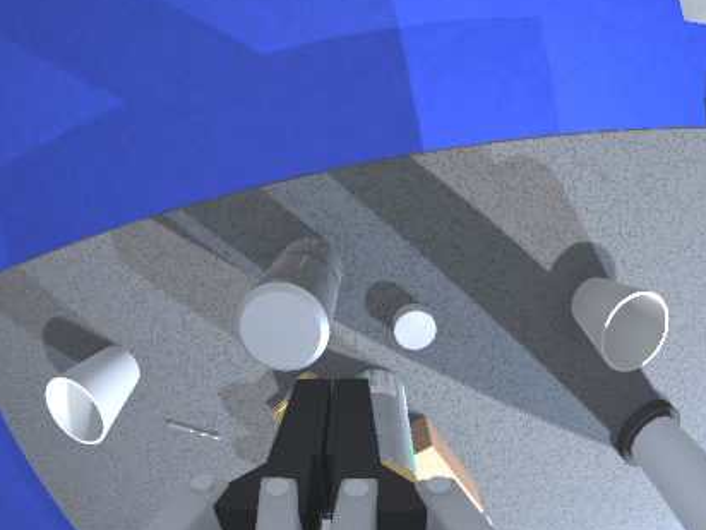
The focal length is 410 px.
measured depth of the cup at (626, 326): 319 millimetres
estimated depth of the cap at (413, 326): 338 millimetres
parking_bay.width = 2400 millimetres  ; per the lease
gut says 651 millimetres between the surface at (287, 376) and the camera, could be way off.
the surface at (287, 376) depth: 375 millimetres
